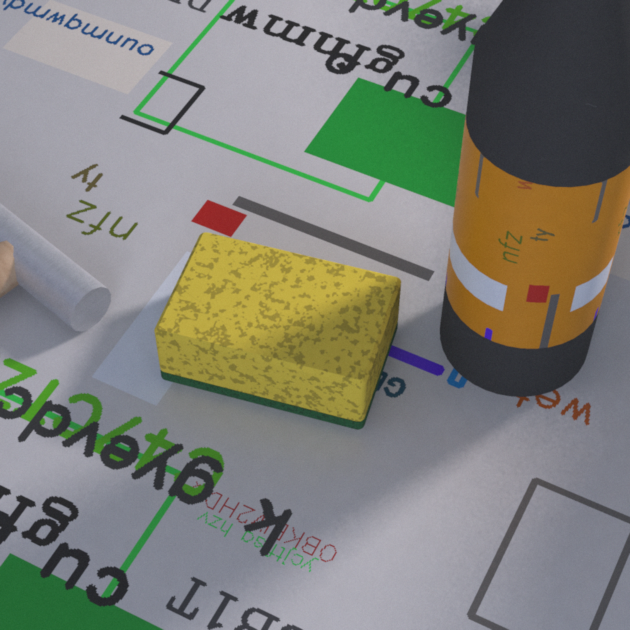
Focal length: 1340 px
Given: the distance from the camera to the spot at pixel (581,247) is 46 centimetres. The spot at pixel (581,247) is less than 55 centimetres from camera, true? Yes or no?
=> Yes.
